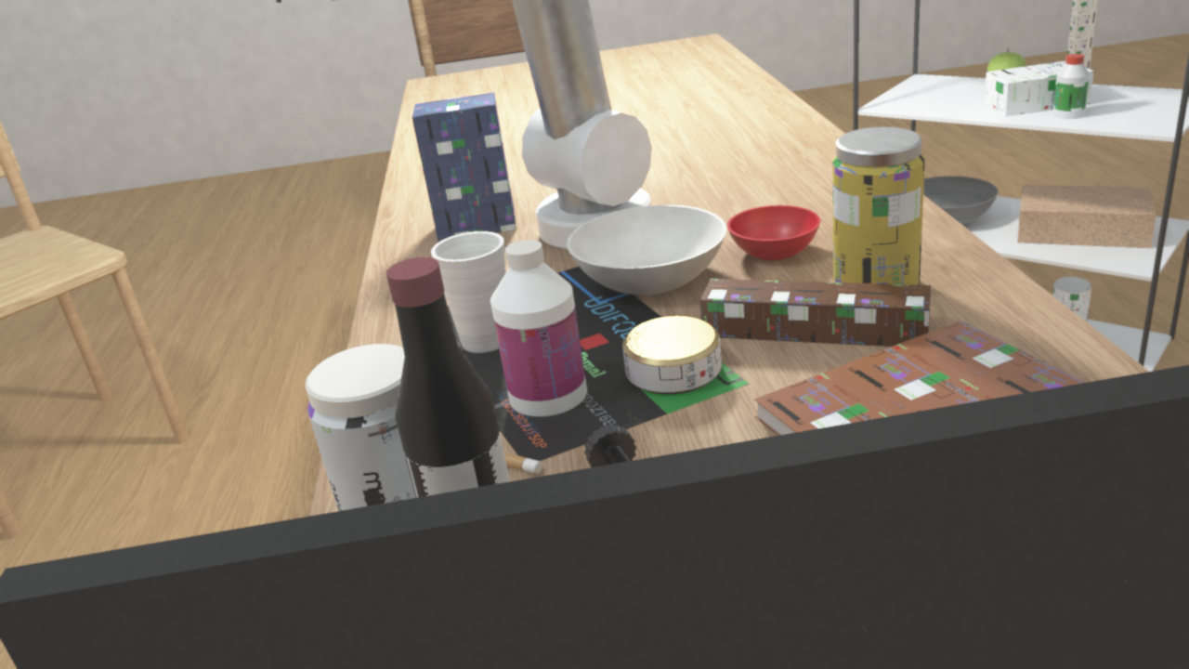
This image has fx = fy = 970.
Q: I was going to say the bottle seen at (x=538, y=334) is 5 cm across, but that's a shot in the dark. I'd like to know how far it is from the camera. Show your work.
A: Physical span ≈ 6.6 cm
Endpoints: (497, 335), (576, 320)
Span in the image = sqrt((576 - 497)^2 + (335 - 320)^2) = 80 px
Depth = focal length * physical span / span in the image = 970 * 6.6 / 80 = 80.0 cm
